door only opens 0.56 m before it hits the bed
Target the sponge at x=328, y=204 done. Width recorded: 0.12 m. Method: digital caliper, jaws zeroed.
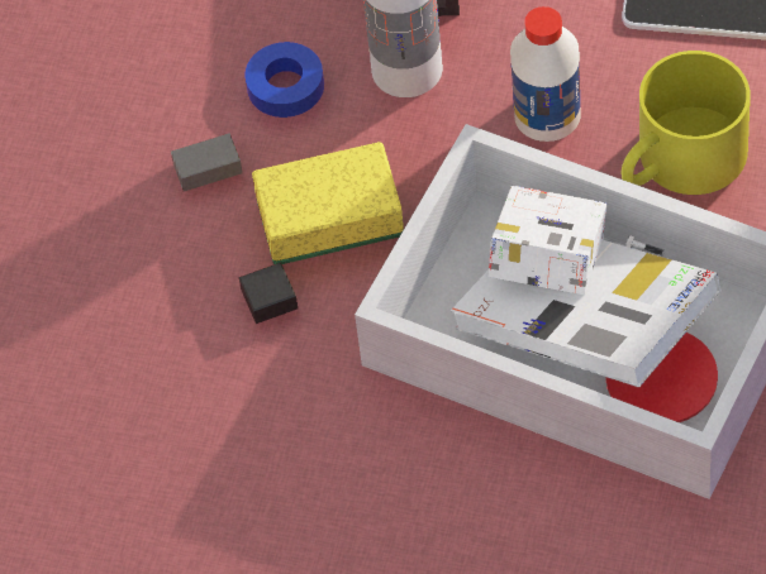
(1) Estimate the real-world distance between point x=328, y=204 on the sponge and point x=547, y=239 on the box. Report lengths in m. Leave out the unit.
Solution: 0.22
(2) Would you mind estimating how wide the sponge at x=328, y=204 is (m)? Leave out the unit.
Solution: 0.12
